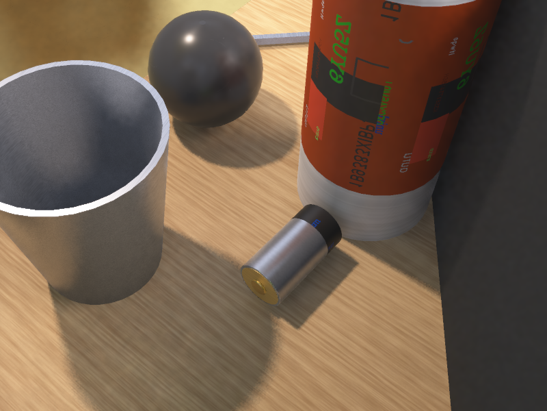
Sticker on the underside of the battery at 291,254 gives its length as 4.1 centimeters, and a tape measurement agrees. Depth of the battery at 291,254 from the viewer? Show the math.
Actual span ≈ 4.1 cm (from the question)
Endpoints: (253, 292), (330, 215)
Span in pixels = √((330 − 253)² + (292 − 215)²) = 109 px
Focal length ≈ 660 px
Distance = focal length × actual span / span in pixels = 660 × 4.1 / 109 = 24.8 cm
